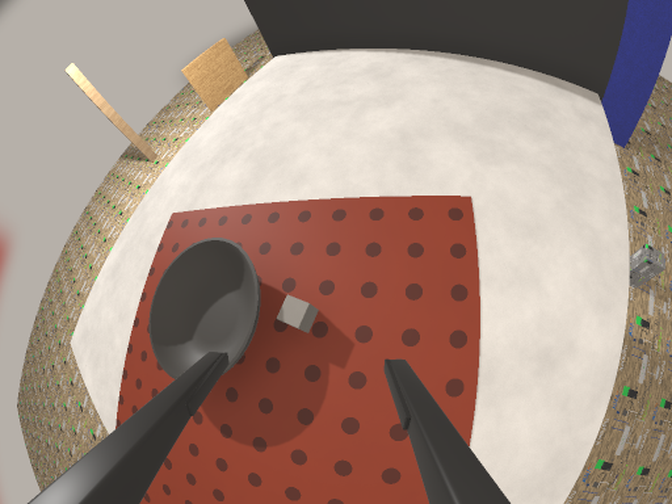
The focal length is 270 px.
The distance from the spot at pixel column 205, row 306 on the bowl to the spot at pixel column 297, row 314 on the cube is 4.6 inches.
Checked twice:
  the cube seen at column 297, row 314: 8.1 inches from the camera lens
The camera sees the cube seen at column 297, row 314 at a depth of 8.1 inches.
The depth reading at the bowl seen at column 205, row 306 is 10.1 inches.
